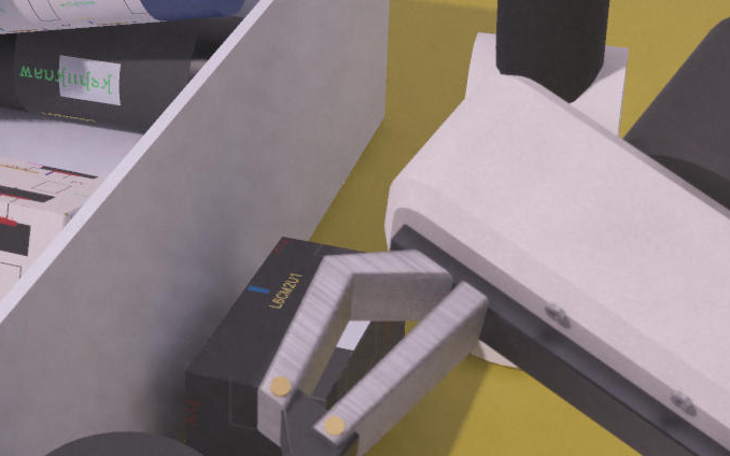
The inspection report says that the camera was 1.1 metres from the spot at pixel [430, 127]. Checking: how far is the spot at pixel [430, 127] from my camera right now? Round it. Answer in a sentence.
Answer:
It's 1.1 metres.
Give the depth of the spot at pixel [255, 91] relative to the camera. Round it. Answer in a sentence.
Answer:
The camera is 0.83 metres from the spot at pixel [255, 91].
